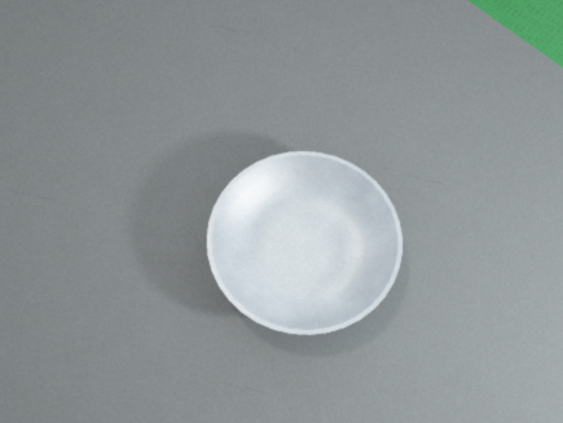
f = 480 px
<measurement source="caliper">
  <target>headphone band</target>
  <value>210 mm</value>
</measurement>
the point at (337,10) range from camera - 429 mm
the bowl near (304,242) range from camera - 339 mm
